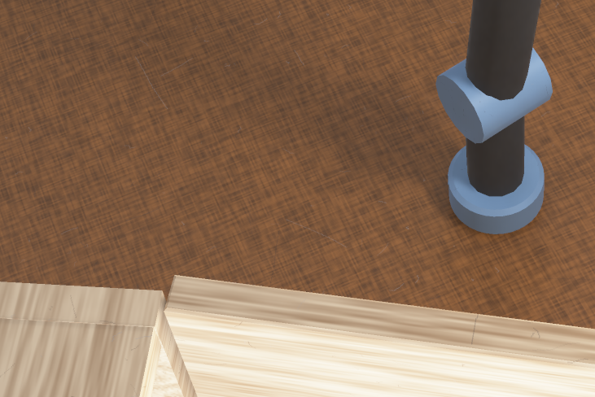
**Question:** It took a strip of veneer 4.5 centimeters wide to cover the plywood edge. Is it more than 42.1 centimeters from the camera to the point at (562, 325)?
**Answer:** Yes.

